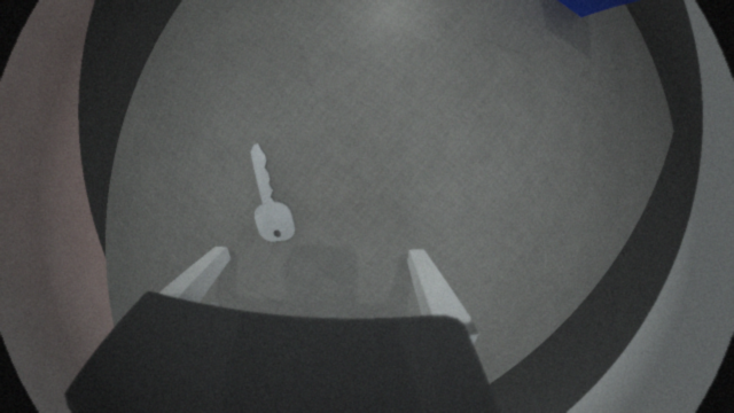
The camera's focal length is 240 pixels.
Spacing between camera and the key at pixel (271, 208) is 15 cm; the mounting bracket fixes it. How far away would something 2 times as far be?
30 cm

